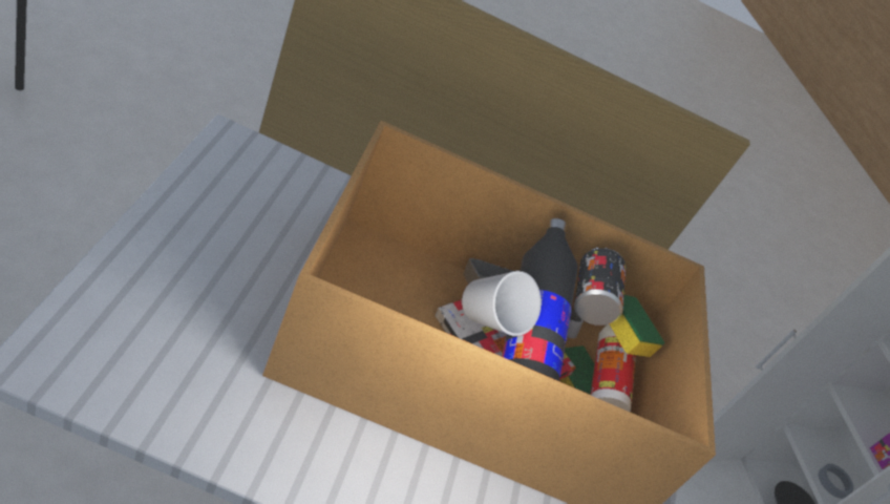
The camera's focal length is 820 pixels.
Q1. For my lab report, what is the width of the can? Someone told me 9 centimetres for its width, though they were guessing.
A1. 7 centimetres.

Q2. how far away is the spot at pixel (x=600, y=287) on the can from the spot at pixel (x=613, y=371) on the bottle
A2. 16 centimetres.

